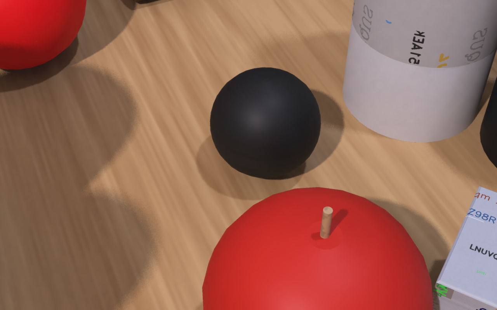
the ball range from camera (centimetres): 26.2
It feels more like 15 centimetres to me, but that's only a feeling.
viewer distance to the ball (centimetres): 26.2
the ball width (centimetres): 4.2
